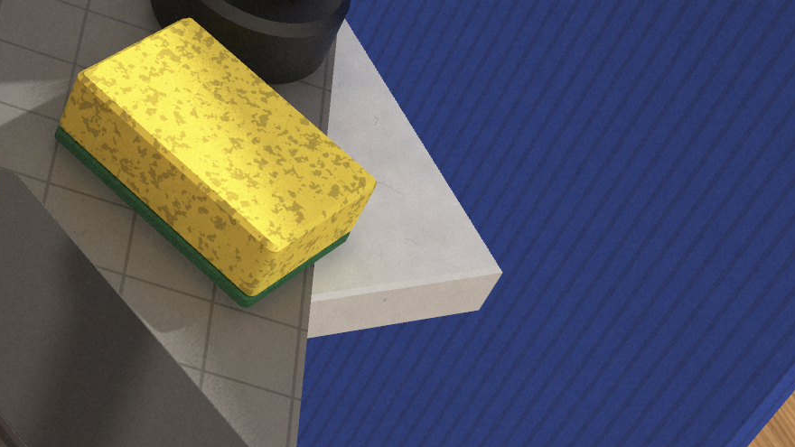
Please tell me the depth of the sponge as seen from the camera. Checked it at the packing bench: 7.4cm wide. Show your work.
Physical size: about 7.4 cm (given)
Endpoints: (151, 224), (273, 90)
Apparent size = sqrt((273 - 151)^2 + (224 - 90)^2) = 181 px
Focal length: about 2160 px
Distance = focal length * physical size / apparent size = 2160 * 7.4 / 181 = 88.3 cm
